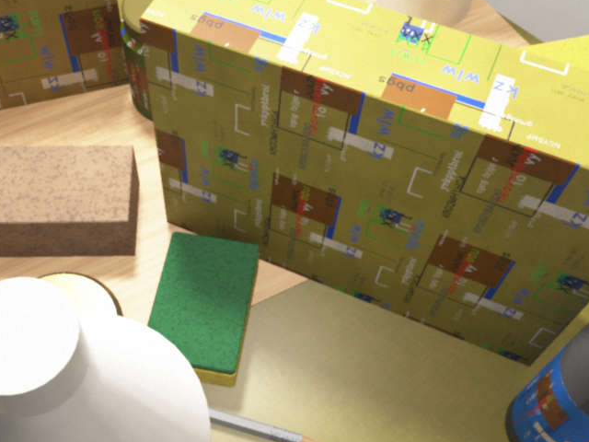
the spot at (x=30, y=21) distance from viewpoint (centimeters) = 54
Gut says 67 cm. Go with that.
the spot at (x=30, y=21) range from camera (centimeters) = 54
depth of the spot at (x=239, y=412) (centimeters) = 48
